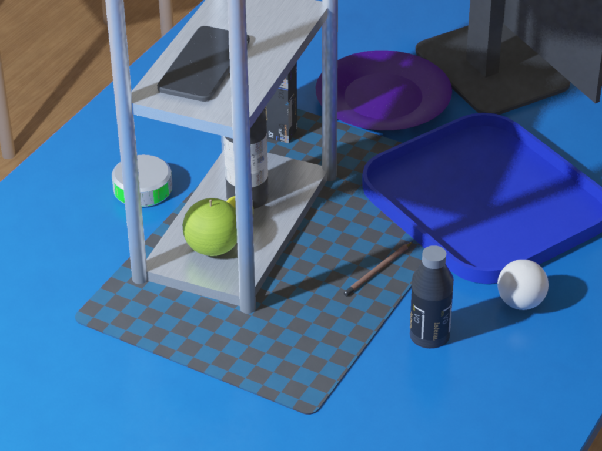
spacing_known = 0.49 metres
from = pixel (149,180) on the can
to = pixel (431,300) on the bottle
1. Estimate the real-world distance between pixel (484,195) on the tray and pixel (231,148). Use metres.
0.38
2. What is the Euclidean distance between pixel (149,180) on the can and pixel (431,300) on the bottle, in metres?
0.49
